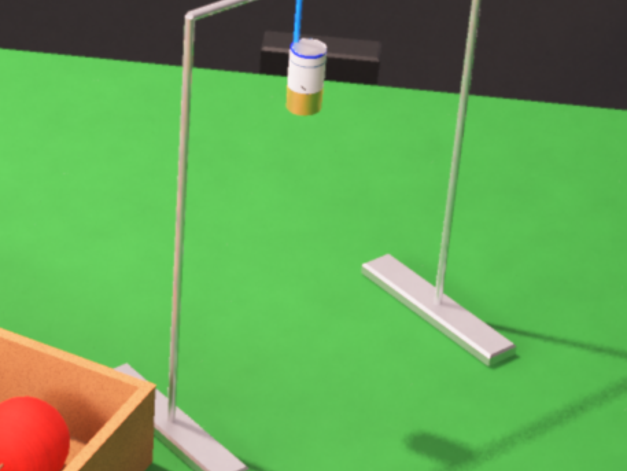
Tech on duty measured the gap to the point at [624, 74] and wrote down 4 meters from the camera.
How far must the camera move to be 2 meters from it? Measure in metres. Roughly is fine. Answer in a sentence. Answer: It works out to 2 meters.
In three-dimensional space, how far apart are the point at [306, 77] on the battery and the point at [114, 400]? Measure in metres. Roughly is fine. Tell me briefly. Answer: Straight line: 0.3 meters.
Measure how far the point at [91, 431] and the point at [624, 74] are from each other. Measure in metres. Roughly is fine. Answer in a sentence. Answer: I get 2.3 meters.
